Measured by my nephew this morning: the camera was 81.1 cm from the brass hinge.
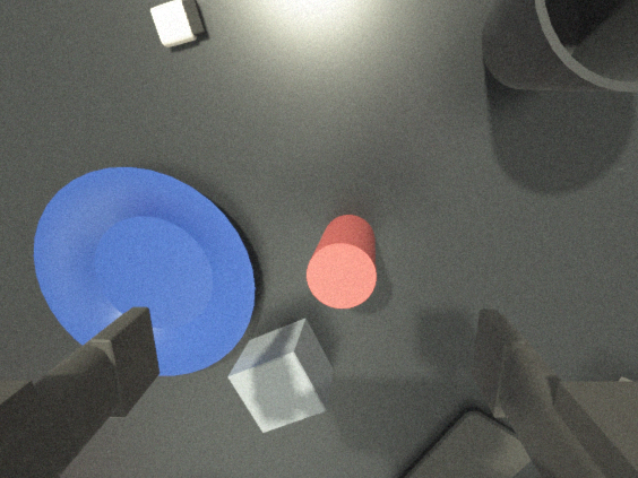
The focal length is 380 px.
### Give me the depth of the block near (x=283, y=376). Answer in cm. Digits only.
23.6

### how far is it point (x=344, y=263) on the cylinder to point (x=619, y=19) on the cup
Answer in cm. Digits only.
17.6

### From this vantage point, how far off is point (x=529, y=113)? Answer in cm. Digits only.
22.1

